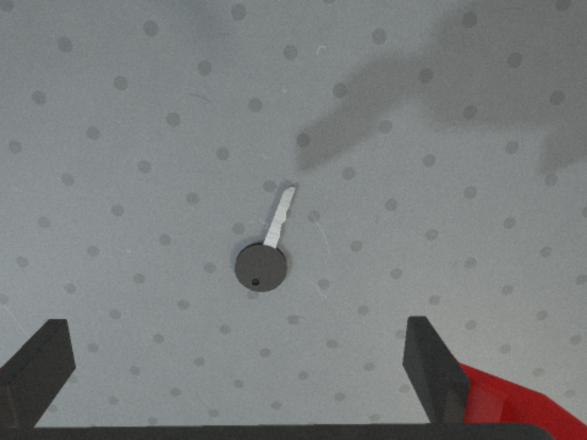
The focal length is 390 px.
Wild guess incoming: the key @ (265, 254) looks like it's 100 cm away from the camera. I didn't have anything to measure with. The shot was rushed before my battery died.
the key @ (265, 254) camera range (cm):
19.2
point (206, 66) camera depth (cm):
16.5
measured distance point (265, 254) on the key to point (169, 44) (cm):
10.2
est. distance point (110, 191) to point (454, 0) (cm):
16.9
